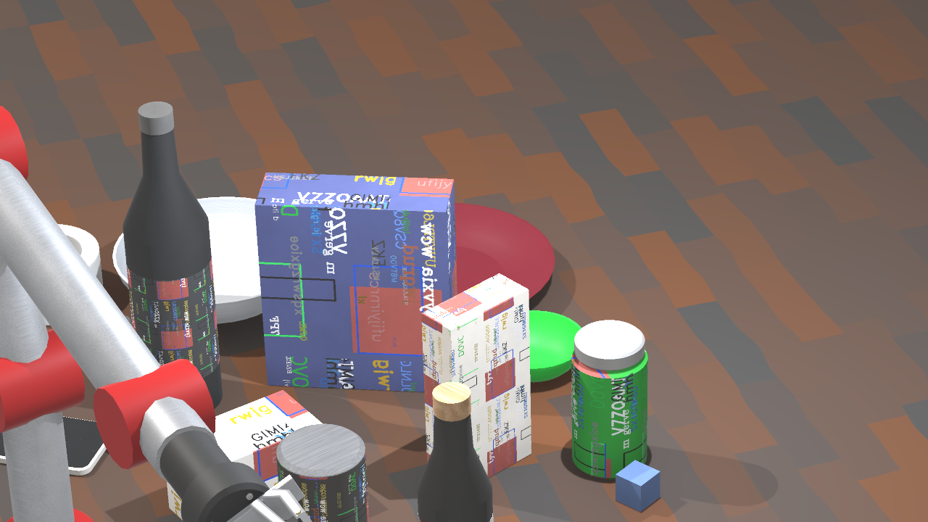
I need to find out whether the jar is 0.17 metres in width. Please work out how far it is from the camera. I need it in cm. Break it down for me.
Real size ≈ 6.5 cm
Opposite edges: (572, 399), (647, 399)
Size in the image = 647 − 572 = 75 px
Focal length ≈ 3010 px
Distance = focal length × real size ÷ size in the image = 3010 × 6.5 ÷ 75 = 260.9 cm
